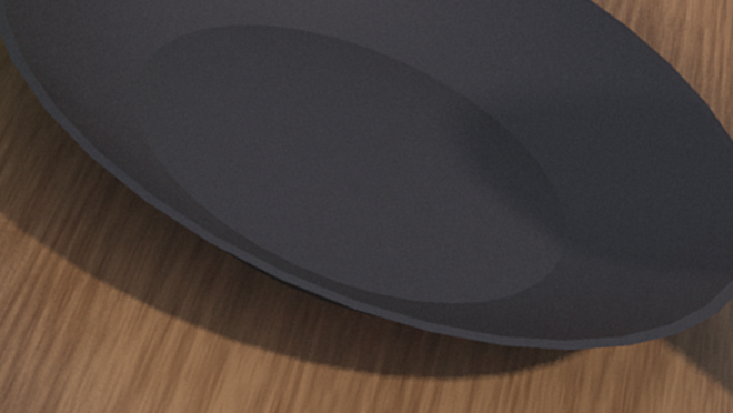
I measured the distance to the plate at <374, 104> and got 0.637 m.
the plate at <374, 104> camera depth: 0.637 m.
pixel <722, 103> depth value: 0.703 m.
